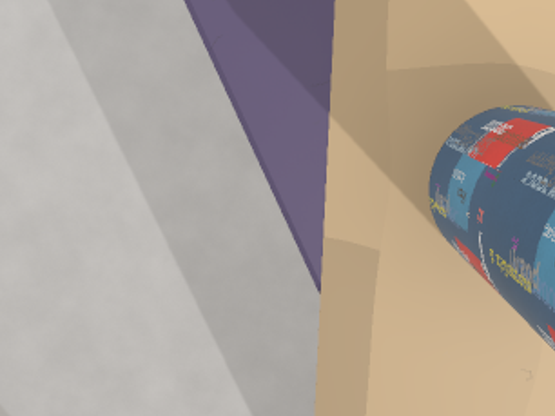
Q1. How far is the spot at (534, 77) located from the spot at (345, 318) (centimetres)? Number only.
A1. 10

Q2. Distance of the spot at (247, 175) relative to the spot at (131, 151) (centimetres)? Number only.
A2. 12.7

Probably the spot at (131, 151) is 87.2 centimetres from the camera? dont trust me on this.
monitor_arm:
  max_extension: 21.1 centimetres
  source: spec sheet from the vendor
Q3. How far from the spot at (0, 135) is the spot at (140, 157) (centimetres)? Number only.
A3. 15.1

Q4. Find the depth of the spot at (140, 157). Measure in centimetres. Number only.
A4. 92.5

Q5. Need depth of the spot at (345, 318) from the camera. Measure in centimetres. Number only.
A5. 29.6

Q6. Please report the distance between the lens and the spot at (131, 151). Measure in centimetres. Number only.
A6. 92.4

